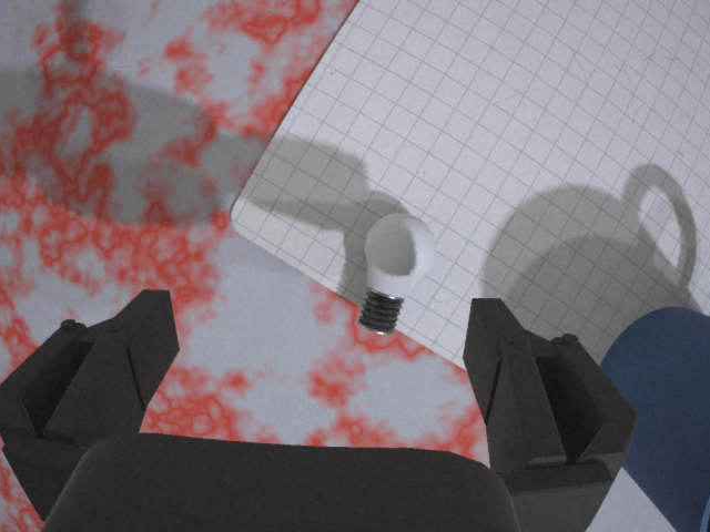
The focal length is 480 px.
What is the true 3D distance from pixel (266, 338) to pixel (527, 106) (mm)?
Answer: 164
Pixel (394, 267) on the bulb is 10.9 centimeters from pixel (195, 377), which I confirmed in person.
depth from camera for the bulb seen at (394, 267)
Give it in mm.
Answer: 169
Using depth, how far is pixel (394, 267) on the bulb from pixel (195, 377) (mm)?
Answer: 109
